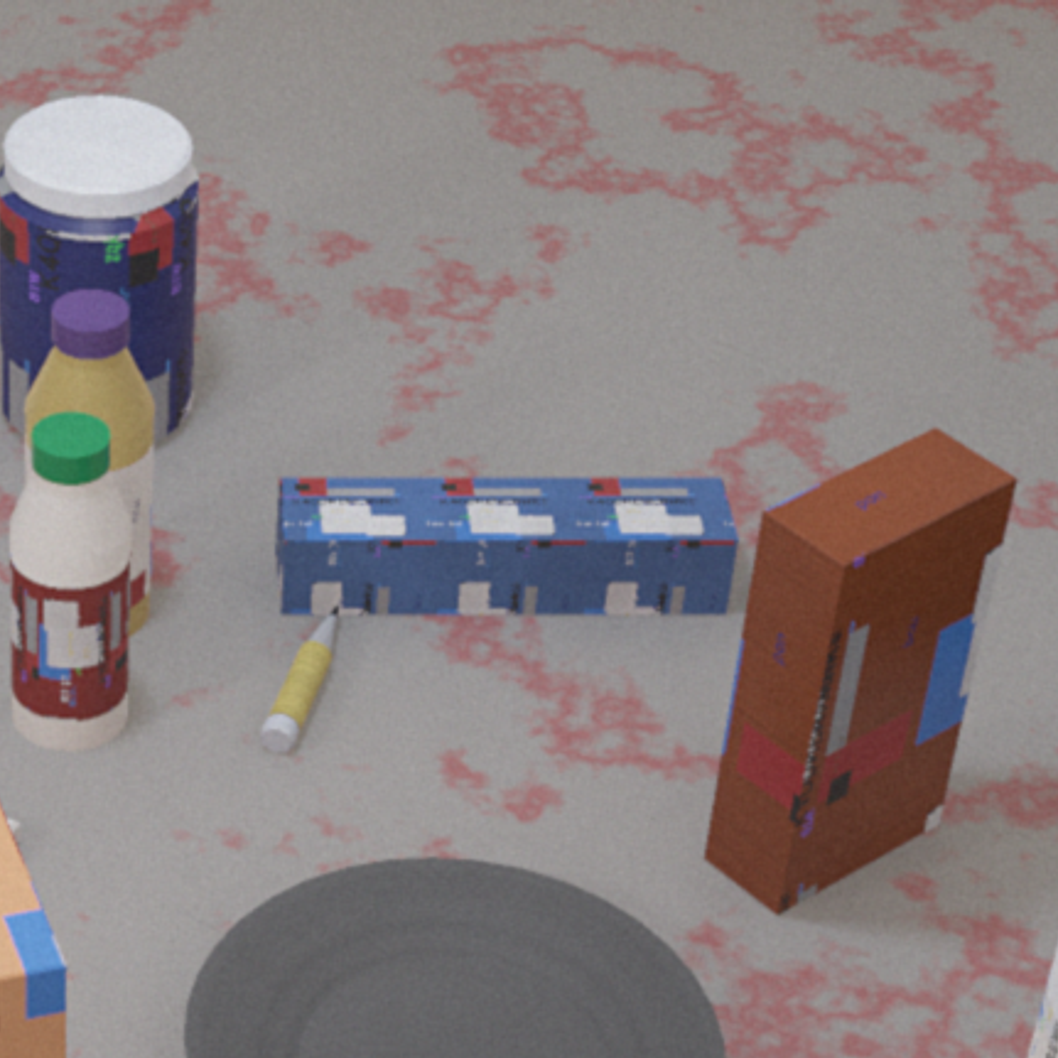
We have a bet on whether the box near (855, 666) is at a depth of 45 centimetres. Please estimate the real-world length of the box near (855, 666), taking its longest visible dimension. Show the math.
Depth ≈ 123.5 cm
Opposite edges: (797, 903), (901, 444)
Apparent size = sqrt((901 - 797)^2 + (903 - 444)^2) = 471 px
Focal length ≈ 3380 px
Actual size = depth * apparent size / focal length = 123.5 * 471 / 3380 = 17.2 cm
